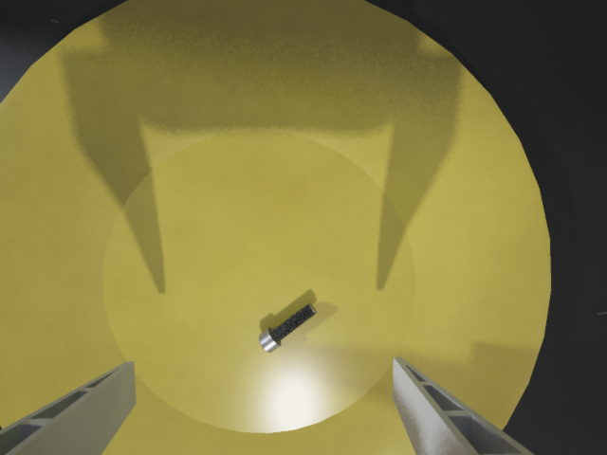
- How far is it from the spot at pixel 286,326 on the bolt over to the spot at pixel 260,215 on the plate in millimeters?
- Approximately 49 millimeters.
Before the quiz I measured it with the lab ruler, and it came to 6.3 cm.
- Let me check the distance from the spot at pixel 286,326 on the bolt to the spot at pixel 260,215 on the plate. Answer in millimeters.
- 63 millimeters.
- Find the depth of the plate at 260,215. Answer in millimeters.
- Approximately 176 millimeters.
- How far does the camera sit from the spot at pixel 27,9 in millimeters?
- Approximately 166 millimeters.
